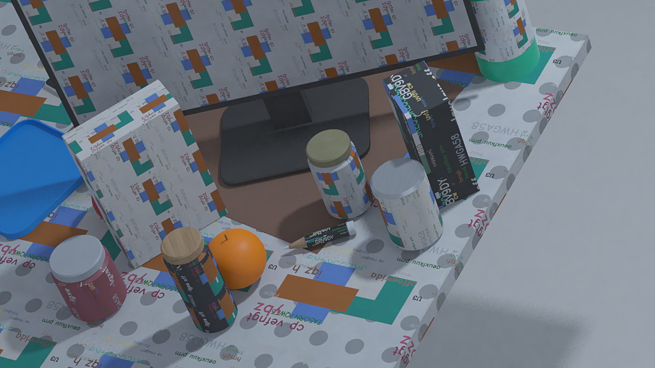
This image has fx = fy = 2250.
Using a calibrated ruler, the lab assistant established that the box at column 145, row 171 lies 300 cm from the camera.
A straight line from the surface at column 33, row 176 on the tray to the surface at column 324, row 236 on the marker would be 51 cm long.
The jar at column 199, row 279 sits 288 cm from the camera.
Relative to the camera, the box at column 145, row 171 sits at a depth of 300 cm.
